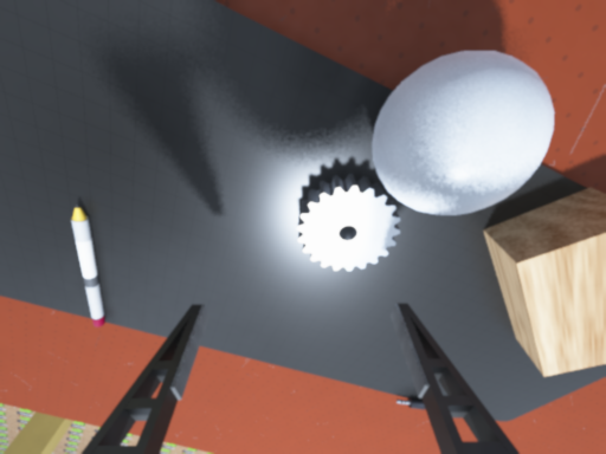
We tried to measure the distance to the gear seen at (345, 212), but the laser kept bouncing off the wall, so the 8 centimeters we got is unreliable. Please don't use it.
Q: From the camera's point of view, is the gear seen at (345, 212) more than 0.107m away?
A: Yep
